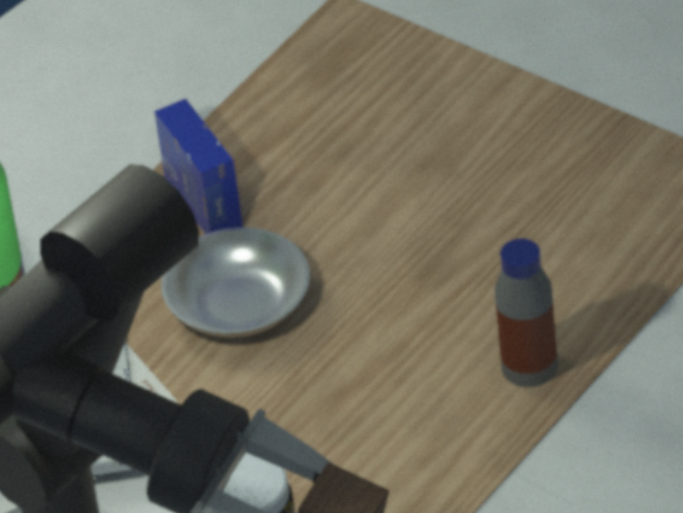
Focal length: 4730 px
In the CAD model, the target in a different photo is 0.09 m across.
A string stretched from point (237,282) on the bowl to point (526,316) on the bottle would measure 0.27 m.
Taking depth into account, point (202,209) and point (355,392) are 0.22 m apart.
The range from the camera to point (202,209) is 3.71 m.
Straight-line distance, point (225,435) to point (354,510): 0.1 m.
